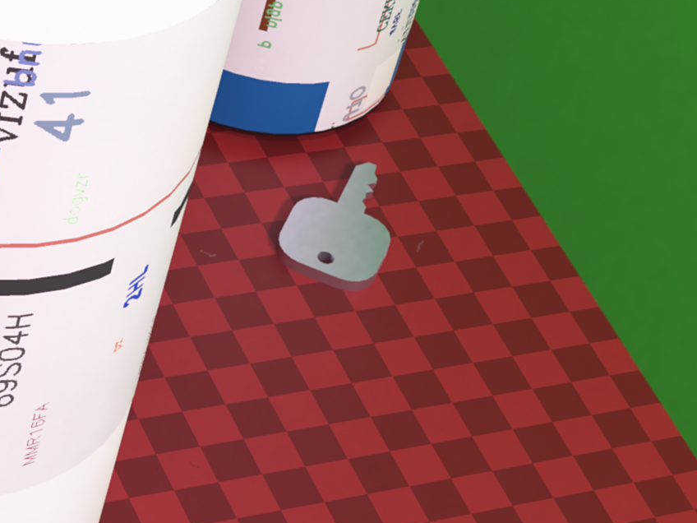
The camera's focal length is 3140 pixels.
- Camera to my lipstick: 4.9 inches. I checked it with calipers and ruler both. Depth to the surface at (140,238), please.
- 22.5 inches
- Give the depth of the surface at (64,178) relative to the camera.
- 21.4 inches
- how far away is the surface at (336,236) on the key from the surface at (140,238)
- 6.5 inches
